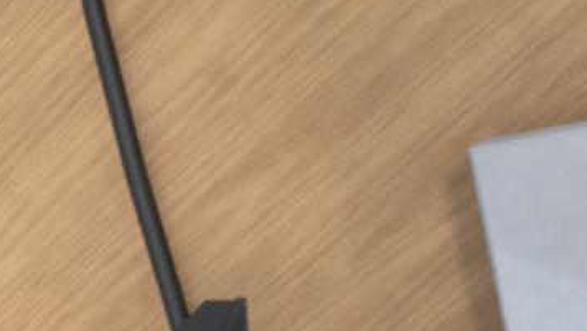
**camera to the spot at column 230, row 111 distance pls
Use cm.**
23.5

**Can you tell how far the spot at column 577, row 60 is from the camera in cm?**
20

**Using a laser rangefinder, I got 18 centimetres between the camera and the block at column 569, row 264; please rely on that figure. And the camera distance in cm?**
18

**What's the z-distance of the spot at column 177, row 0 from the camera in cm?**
23.2

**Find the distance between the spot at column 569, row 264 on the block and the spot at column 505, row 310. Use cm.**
1.7

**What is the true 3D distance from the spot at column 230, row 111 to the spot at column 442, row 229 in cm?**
6

